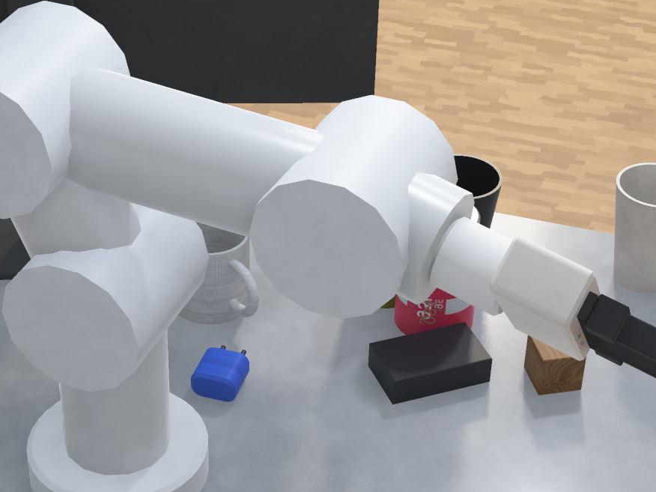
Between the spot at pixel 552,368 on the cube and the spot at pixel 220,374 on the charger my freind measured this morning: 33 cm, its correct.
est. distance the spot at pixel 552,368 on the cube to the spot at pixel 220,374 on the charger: 33 cm
